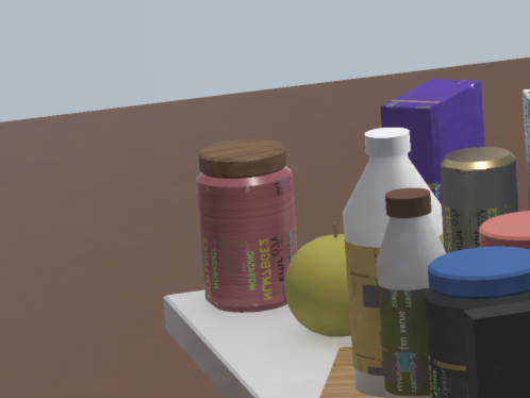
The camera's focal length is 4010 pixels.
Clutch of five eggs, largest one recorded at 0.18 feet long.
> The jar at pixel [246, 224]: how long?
Maybe 0.4 feet.
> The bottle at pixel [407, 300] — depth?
8.6 feet.
